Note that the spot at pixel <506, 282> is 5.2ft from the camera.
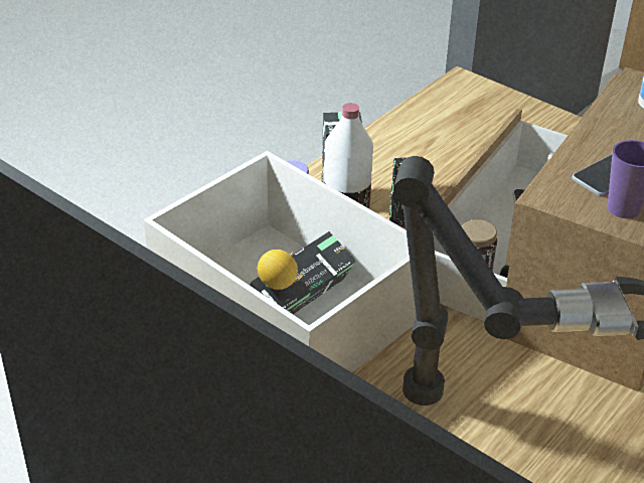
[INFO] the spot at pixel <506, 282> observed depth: 5.2ft
